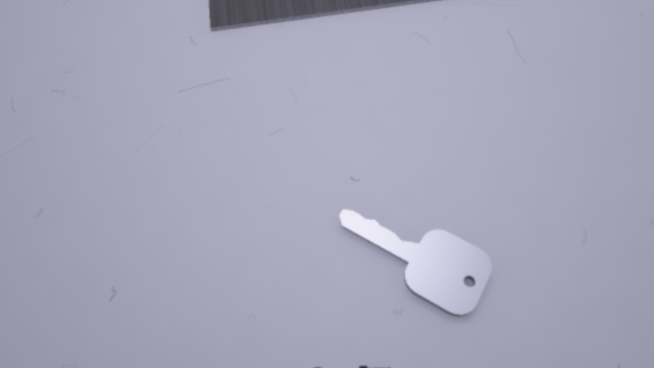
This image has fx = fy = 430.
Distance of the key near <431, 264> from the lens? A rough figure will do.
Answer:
15 cm
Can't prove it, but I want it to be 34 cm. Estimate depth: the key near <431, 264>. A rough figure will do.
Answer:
15 cm
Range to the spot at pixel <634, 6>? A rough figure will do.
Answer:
21 cm
